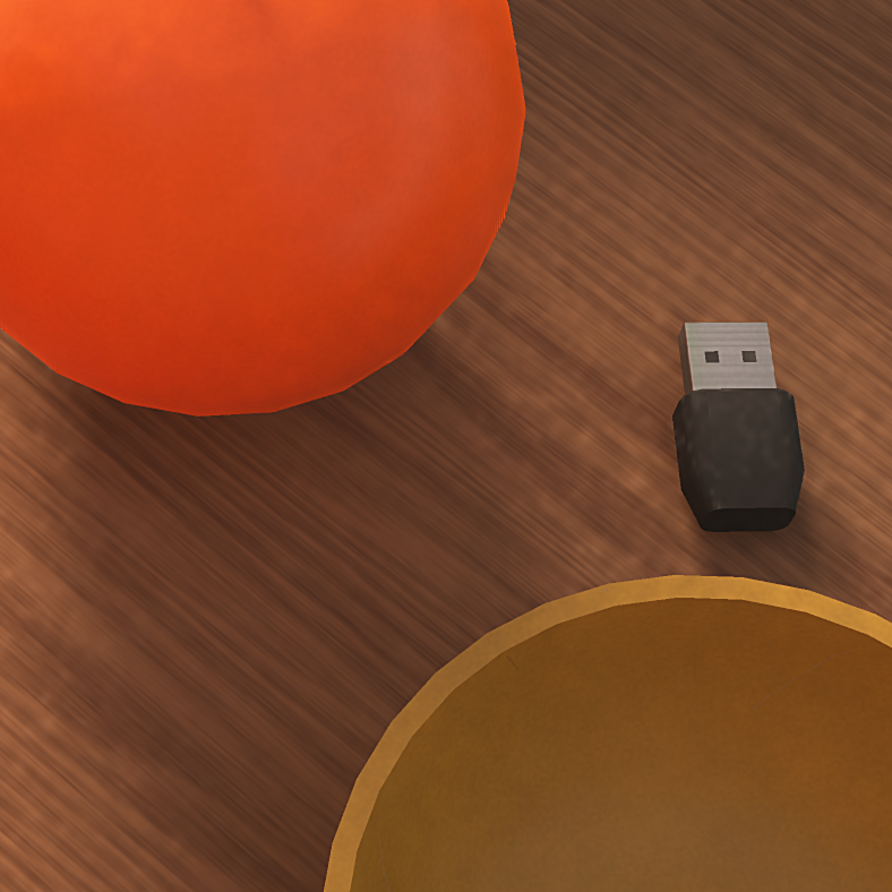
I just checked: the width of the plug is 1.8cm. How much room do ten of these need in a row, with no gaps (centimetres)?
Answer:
18
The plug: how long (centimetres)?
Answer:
3.3
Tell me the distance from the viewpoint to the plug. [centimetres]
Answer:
36.7
